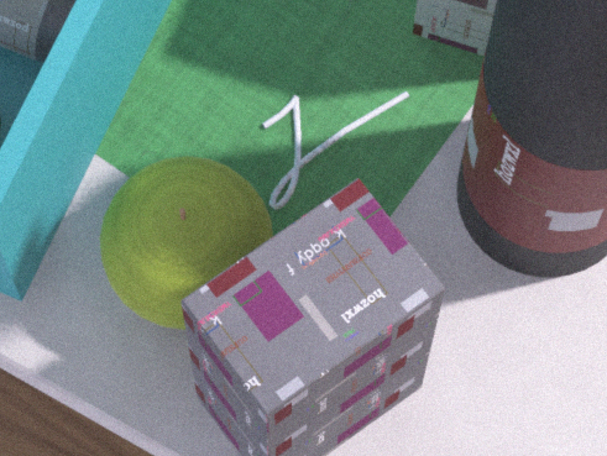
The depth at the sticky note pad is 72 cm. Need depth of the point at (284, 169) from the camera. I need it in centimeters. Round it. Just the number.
108
